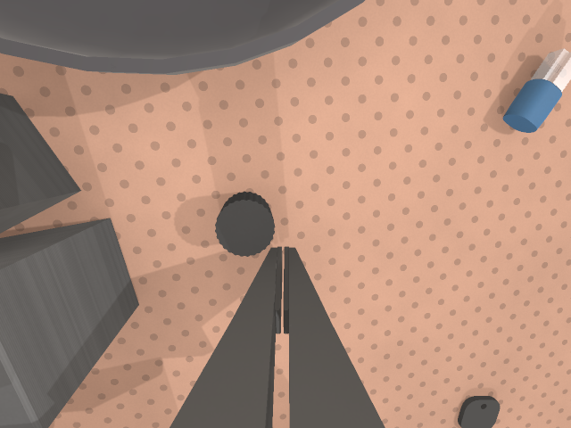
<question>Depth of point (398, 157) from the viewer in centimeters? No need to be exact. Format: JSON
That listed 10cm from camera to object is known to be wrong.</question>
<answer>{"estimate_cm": 13}</answer>
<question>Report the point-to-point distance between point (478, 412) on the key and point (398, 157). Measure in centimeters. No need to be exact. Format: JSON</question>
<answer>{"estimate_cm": 17}</answer>
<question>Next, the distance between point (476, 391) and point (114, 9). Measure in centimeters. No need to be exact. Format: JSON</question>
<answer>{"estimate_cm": 26}</answer>
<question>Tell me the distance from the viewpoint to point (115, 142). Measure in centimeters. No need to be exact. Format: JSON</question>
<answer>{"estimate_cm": 11}</answer>
